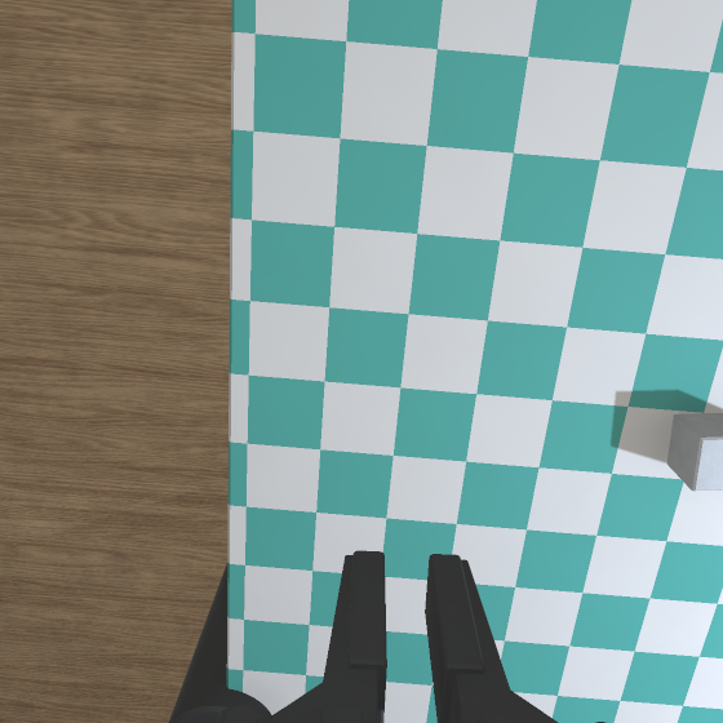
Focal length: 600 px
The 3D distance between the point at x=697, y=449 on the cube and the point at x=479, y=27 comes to 281mm.
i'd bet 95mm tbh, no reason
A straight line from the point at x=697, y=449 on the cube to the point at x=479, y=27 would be 281mm long.
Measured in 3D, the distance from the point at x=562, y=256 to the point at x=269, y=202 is 182mm.
